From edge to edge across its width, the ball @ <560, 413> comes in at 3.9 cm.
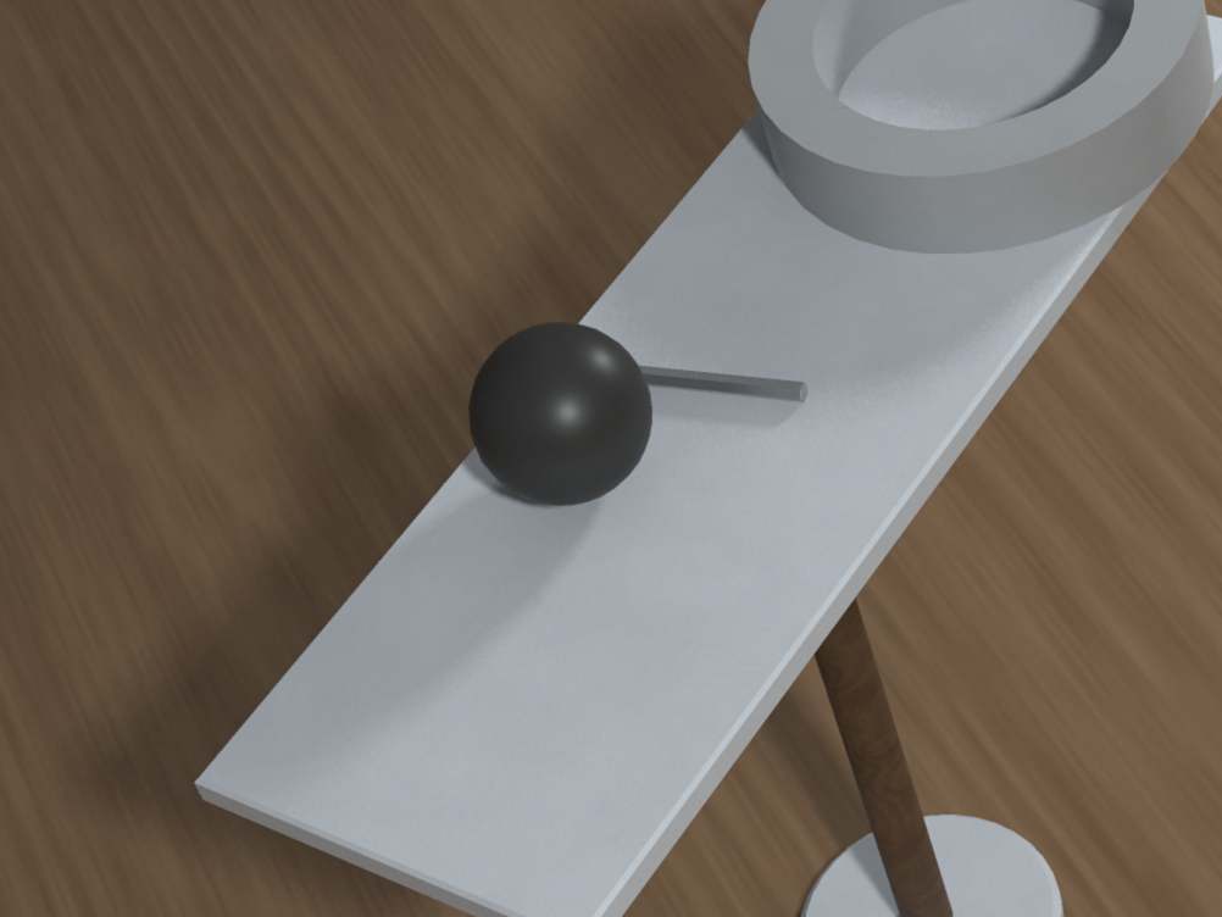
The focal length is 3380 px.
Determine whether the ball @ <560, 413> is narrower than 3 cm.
no

